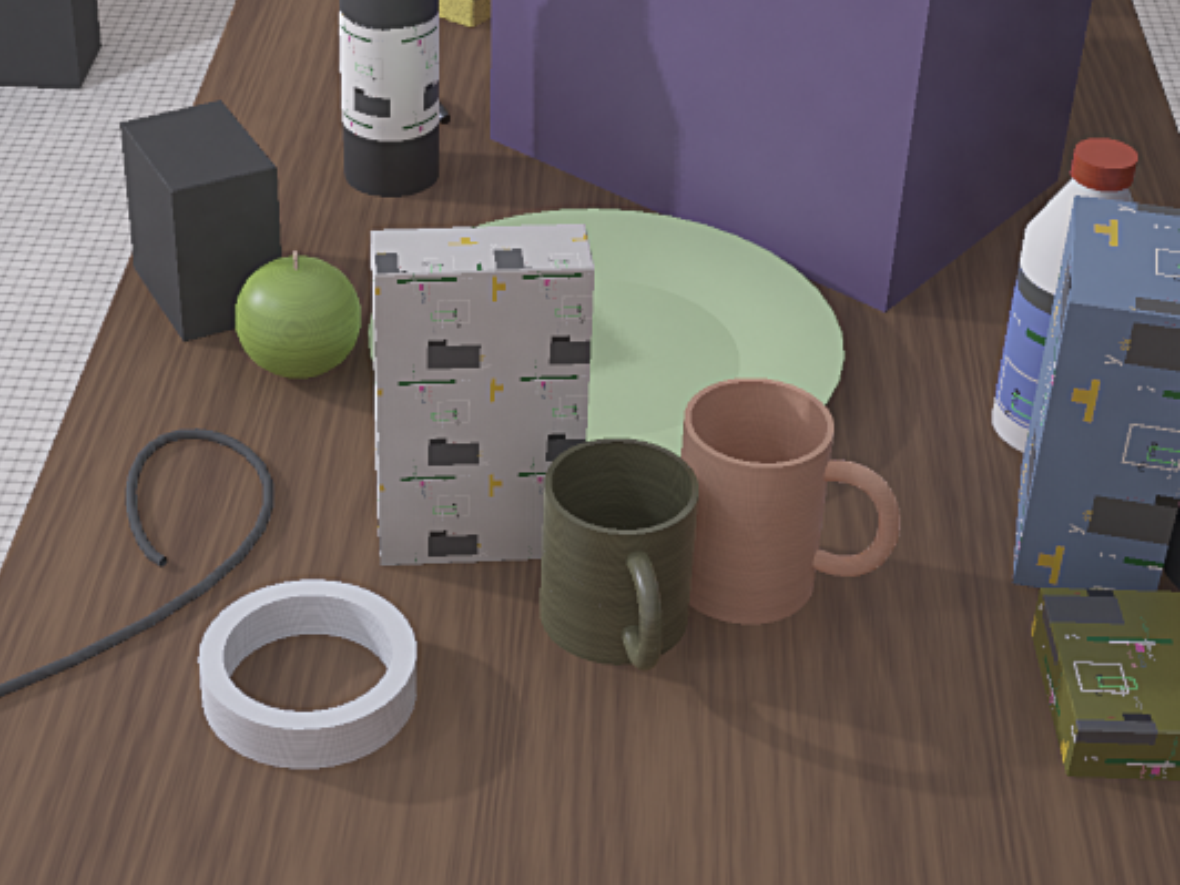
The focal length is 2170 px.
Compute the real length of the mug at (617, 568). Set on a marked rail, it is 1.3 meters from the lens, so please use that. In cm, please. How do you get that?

Distance from the camera = 130.0 cm (as stated)
Edges: (607, 661), (625, 439)
Apparent size = √((625 - 607)² + (661 - 439)²) = 223 px
True size = distance from the camera × apparent size / focal length = 130.0 × 223 / 2170 = 13.4 cm
